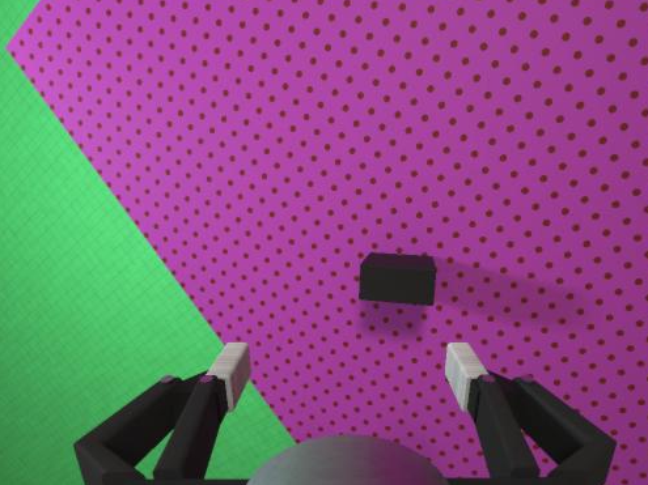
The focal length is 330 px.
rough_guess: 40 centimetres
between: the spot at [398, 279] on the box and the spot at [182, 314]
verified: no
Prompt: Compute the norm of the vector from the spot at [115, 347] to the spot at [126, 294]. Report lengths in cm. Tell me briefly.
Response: I'd say 27.2 cm.

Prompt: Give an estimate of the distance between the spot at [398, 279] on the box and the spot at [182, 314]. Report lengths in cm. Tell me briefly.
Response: My estimate is 134.5 cm.

